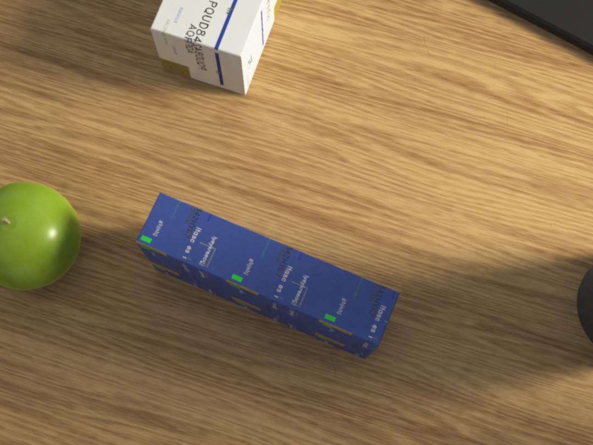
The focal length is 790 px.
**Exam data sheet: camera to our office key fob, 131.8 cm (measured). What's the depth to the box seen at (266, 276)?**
53 cm from the camera.

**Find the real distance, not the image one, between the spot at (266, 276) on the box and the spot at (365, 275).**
Roughly 12 cm in a straight line.

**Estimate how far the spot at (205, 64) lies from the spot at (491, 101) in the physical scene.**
Looks like 24 cm.

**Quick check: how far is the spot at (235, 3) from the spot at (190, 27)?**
Roughly 4.1 cm in a straight line.

